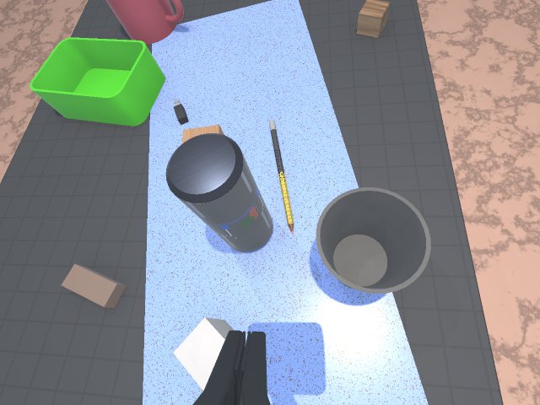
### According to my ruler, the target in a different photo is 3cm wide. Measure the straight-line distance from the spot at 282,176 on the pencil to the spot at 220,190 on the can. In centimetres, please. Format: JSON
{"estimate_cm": 14.9}

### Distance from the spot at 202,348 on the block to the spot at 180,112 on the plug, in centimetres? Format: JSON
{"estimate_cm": 28.4}

